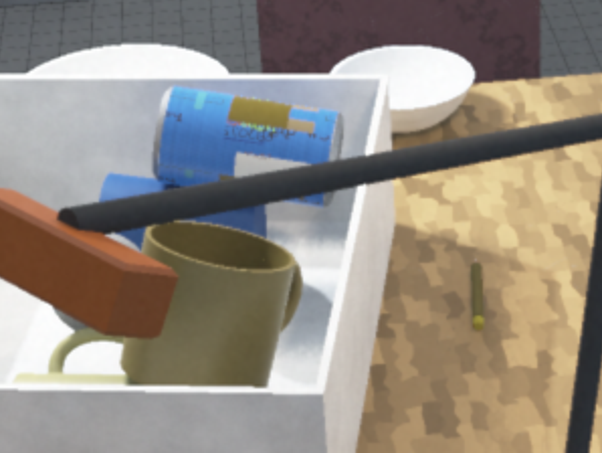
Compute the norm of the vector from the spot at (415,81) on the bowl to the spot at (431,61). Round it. about 2 centimeters
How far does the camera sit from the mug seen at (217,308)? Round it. about 118 centimeters
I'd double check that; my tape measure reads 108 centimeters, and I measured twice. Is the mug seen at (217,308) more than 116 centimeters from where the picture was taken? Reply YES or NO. NO
